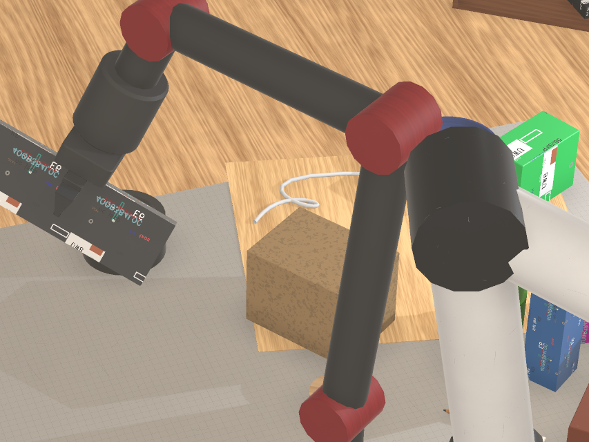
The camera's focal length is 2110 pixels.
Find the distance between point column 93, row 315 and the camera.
~231 centimetres.

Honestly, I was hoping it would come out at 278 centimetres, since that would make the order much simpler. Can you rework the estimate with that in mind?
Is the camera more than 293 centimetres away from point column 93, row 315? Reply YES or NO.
NO.

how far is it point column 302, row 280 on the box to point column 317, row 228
~8 centimetres.

